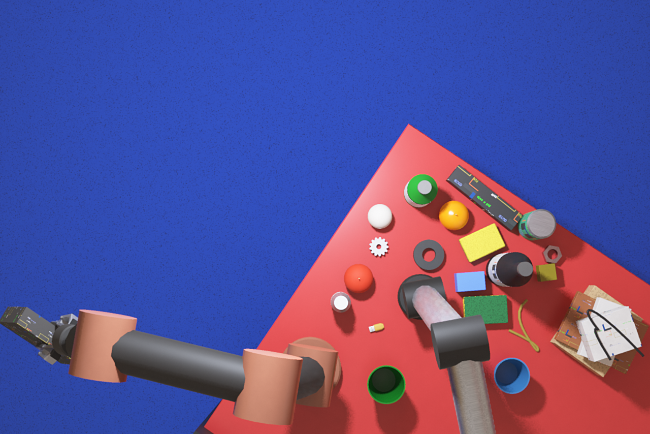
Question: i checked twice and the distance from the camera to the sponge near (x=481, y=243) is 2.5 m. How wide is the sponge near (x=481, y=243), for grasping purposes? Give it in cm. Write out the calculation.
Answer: Depth = 250.0 cm, as given
Edges: (476, 231), (487, 254)
Size in the image = sqrt((487 - 476)**2 + (254 - 231)**2) = 25 px
Focal length ~ 1080 px
Physical size = depth * size in the image / focal length = 250.0 * 25 / 1080 = 5.8 cm
